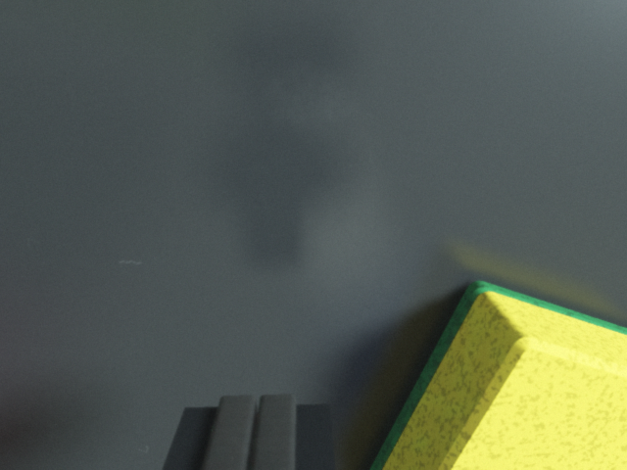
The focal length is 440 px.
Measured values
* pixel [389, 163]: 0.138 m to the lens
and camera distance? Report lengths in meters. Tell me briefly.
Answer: Using the given value, 0.138 m.
